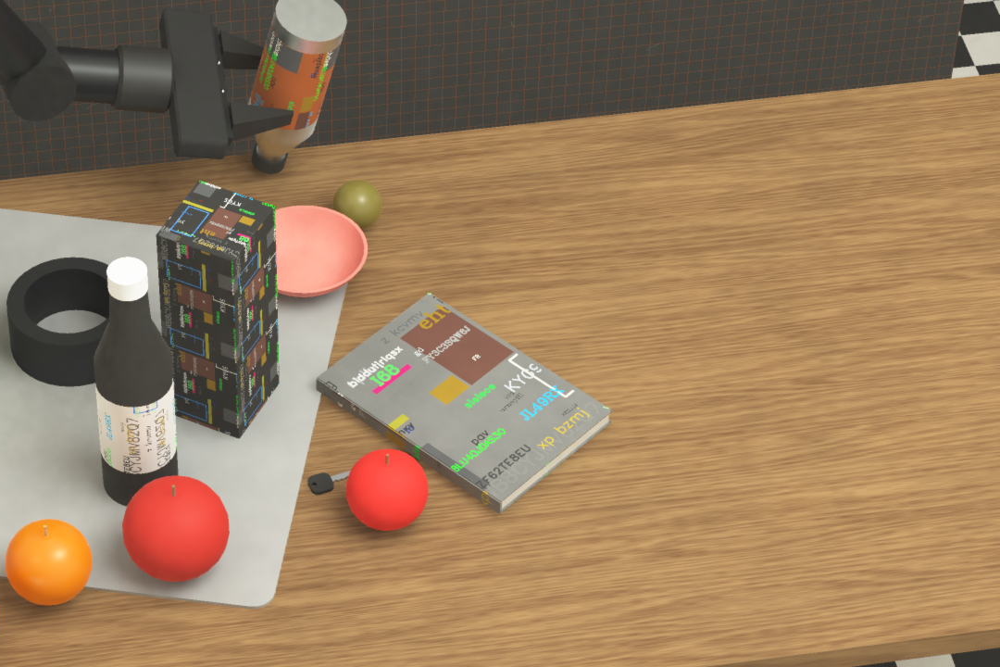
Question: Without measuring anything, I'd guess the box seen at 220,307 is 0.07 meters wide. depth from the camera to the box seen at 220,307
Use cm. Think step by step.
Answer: True size ≈ 9.6 cm
Edge pixels: (160, 311), (276, 308)
Size in the image = sqrt((276 - 160)^2 + (311 - 308)^2) = 116 px
Focal length ≈ 3370 px
Depth = focal length * true size / size in the image = 3370 * 9.6 / 116 = 278.9 cm
